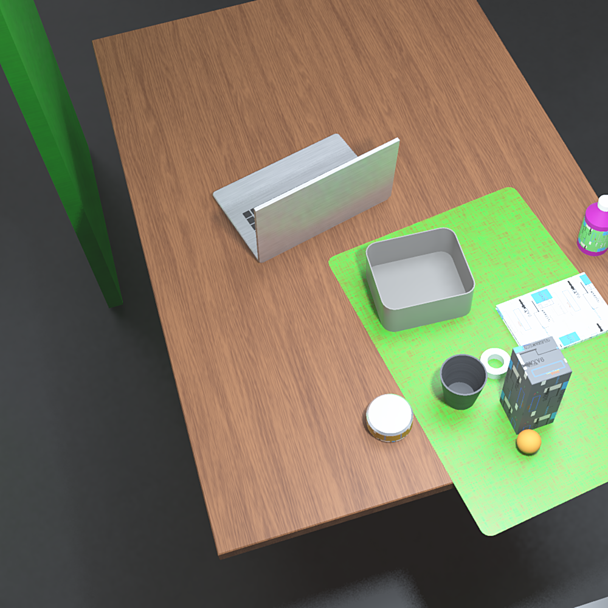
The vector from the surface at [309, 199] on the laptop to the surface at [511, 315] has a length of 0.45 metres.
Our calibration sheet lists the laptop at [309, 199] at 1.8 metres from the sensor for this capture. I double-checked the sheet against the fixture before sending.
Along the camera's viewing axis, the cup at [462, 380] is 1.73 metres out.
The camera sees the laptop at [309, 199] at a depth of 1.8 metres.
